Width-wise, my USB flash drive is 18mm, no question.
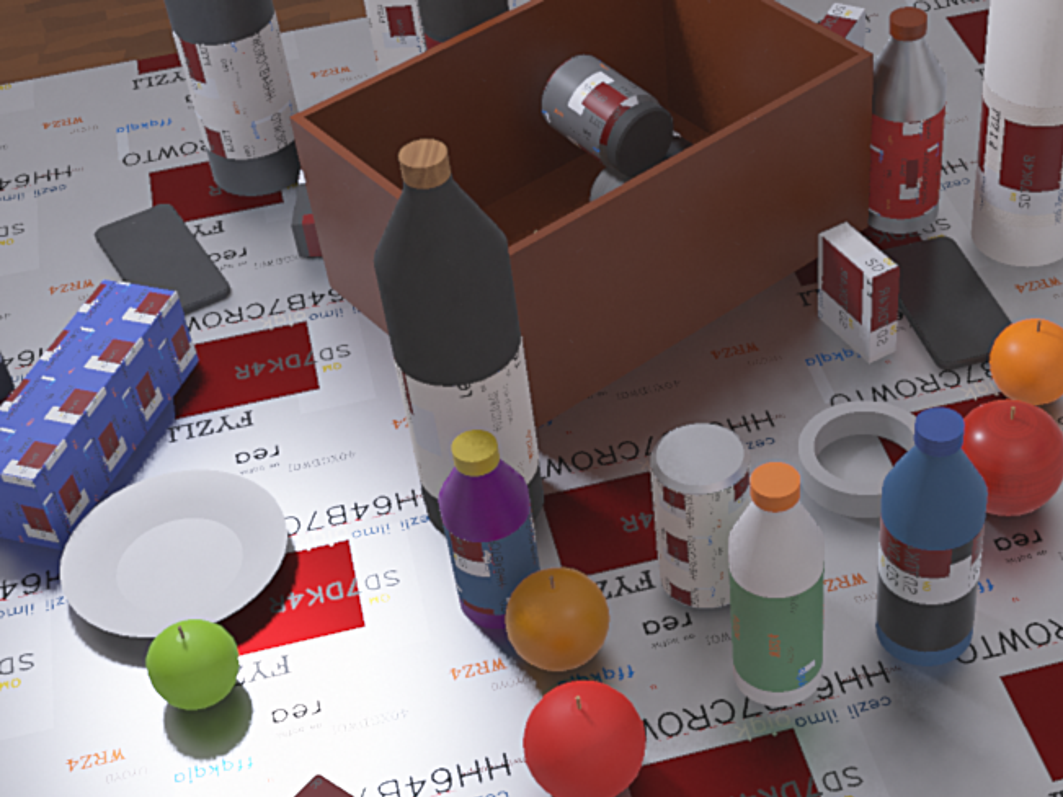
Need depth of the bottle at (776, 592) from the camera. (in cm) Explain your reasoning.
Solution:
True size ≈ 5.8 cm
Edges: (730, 583), (823, 583)
Apparent size = 823 - 730 = 93 px
Focal length ≈ 1820 px
Depth = focal length * true size / apparent size = 1820 * 5.8 / 93 = 113.5 cm
